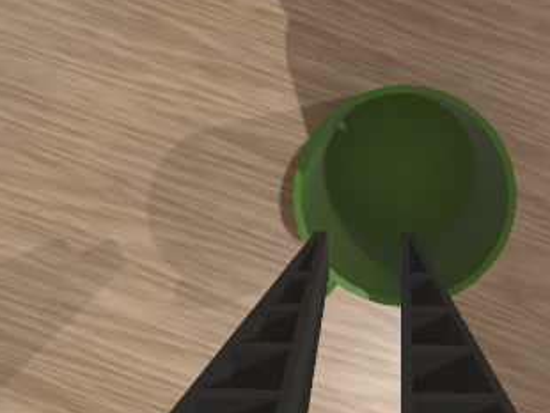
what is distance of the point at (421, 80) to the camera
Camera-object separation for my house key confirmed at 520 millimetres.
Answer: Roughly 298 millimetres
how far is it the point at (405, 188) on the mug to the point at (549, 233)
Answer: Roughly 81 millimetres
